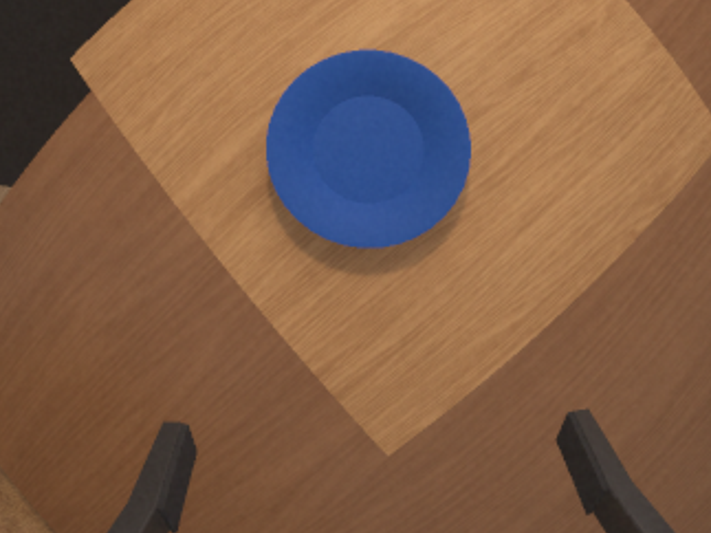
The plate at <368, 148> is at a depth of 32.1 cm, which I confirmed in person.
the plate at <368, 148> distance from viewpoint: 32.1 cm
